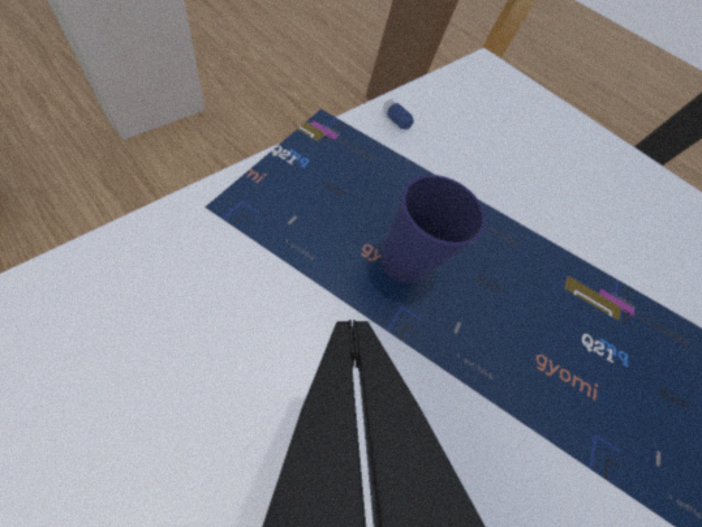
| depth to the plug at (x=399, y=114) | 43 cm |
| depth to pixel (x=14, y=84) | 144 cm |
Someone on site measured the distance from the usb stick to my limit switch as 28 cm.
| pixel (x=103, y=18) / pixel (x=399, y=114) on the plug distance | 131 cm |
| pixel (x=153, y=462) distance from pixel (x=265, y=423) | 8 cm |
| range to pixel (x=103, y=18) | 106 cm |
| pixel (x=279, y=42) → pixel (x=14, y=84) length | 143 cm |
